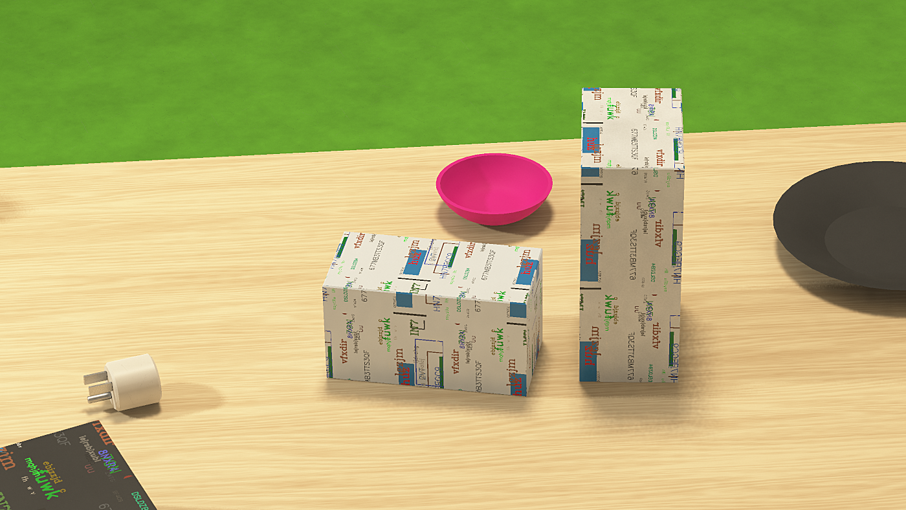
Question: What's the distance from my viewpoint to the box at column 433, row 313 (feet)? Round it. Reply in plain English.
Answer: 6 feet.

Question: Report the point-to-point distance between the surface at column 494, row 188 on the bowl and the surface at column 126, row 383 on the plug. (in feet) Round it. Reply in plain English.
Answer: approx 1 foot

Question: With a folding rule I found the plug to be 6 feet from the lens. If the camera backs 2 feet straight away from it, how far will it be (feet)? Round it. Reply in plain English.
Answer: That comes to 8 feet.

